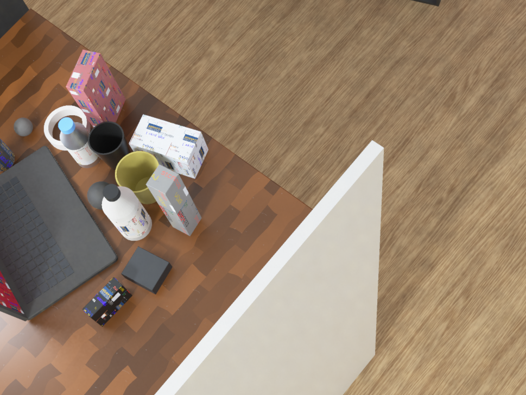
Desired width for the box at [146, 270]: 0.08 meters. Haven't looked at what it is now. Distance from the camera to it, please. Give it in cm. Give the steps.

Physical span ≈ 7.9 cm
Edge pixels: (129, 260), (164, 279)
Span in the image = √((164 - 129)² + (279 - 260)²) = 40 px
Focal length ≈ 770 px
Depth = focal length · physical span / span in the image = 770 · 7.9 / 40 = 152.1 cm
